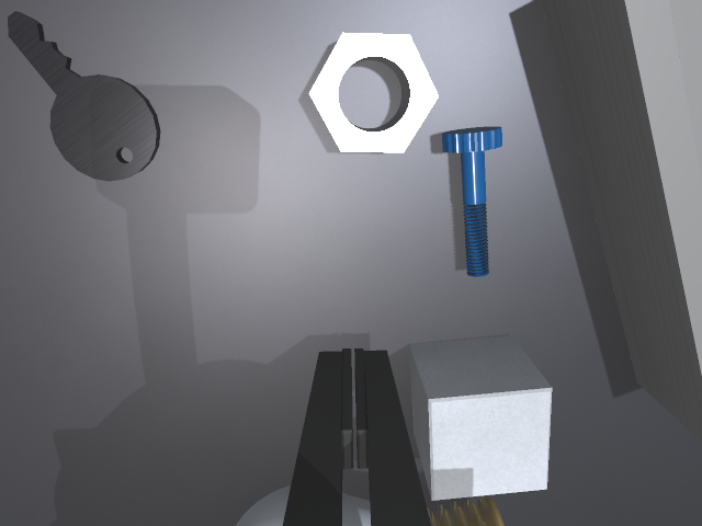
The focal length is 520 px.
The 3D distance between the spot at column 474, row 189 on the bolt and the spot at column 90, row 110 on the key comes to 0.095 m.
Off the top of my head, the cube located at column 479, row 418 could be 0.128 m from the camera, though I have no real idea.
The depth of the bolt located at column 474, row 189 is 0.13 m.
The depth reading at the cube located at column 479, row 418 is 0.127 m.
